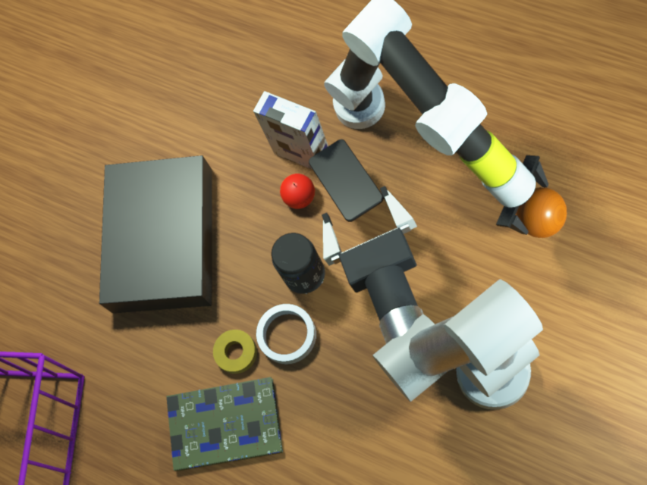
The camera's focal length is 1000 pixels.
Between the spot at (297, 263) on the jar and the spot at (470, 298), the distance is 0.3 m.
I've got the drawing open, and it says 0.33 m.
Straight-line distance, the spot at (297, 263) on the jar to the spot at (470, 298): 0.33 m.
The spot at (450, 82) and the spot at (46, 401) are 1 m apart.
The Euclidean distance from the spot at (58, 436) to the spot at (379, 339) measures 0.61 m.
